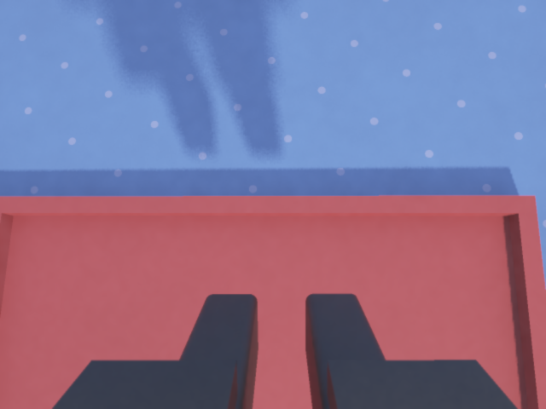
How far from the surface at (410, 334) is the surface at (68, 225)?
Roughly 14.7 cm.
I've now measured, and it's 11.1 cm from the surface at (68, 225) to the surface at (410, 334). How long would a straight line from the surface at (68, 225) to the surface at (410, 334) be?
11.1 cm.
